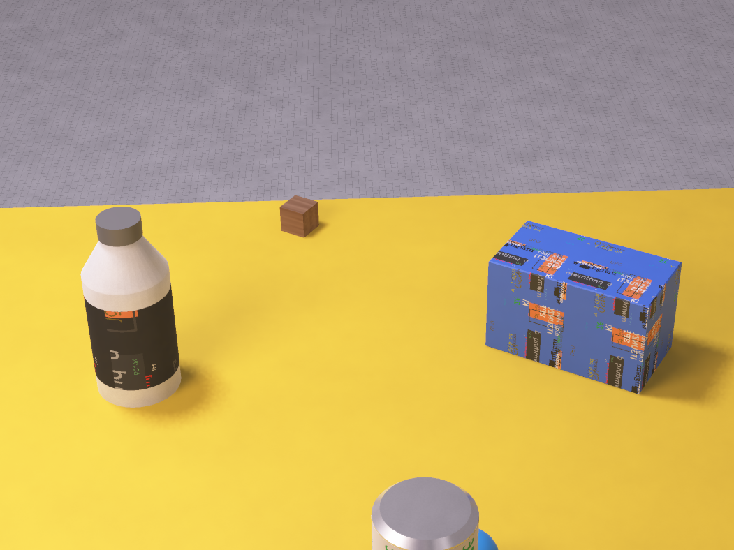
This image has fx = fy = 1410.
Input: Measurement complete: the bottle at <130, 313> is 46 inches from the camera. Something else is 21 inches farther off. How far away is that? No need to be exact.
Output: 67 inches
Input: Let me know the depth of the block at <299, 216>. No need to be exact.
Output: 57 inches
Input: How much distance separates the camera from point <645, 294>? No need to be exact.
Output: 47 inches
